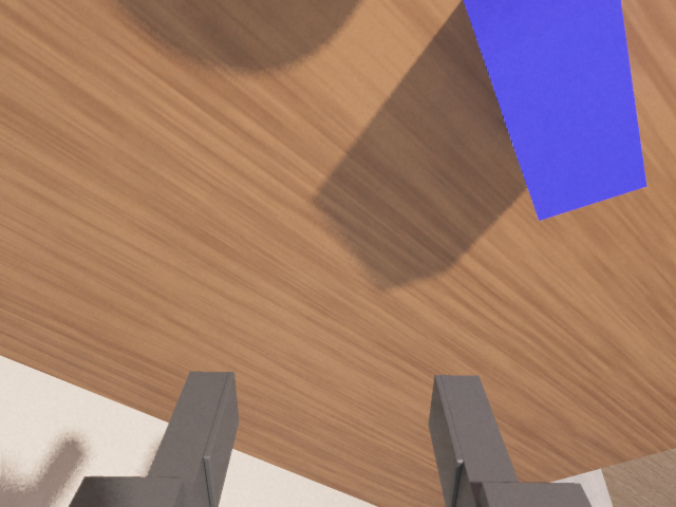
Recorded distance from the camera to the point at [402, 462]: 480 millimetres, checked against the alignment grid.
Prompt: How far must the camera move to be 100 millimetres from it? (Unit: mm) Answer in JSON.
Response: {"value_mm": 380}

